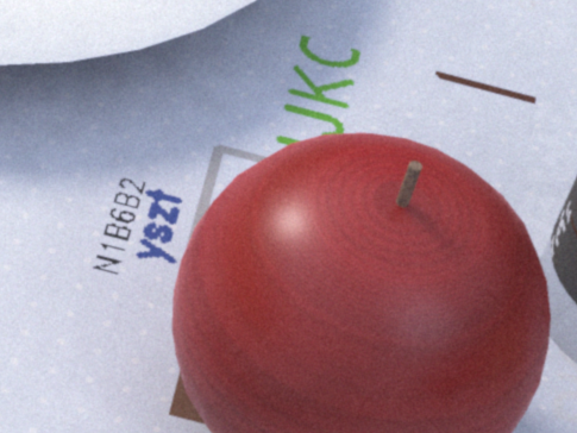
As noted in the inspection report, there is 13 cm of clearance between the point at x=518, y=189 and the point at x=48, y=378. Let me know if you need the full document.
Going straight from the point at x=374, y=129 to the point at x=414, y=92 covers 2 cm.
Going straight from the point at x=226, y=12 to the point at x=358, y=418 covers 14 cm.
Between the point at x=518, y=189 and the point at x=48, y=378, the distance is 13 cm.
